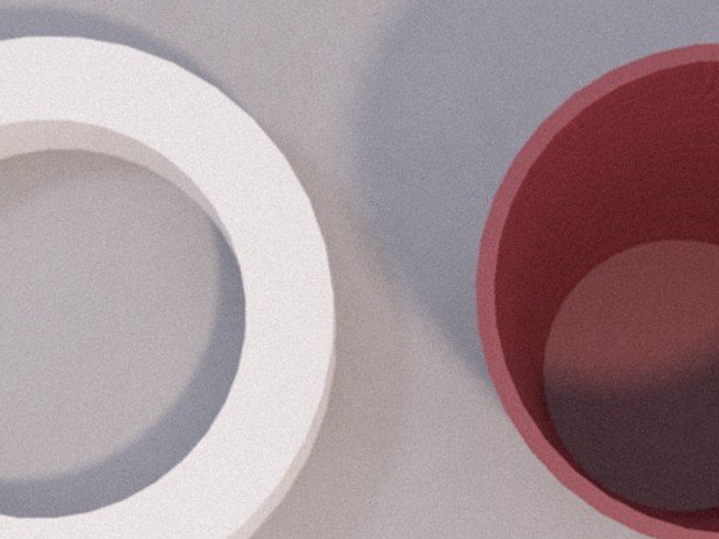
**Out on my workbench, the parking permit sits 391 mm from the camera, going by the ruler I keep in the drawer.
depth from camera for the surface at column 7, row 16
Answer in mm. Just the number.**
539

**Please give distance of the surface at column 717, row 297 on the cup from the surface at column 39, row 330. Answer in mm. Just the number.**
133

